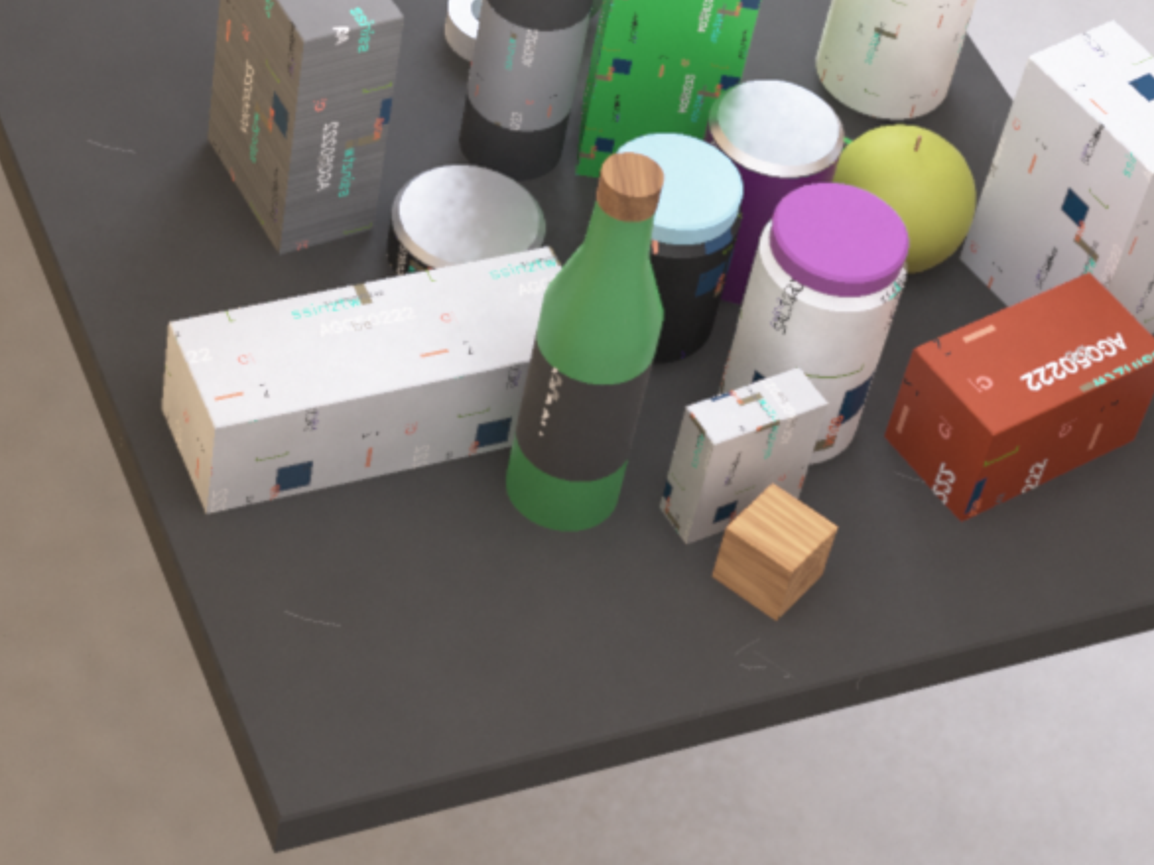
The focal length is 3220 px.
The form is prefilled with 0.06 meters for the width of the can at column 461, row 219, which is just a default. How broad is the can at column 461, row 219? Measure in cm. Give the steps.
Depth ~ 176.4 cm
Edges: (390, 227), (534, 199)
Size in pixels = sqrt((534 - 390)**2 + (227 - 199)**2) = 147 px
True size = depth * size in pixels / focal length = 176.4 * 147 / 3220 = 8.1 cm
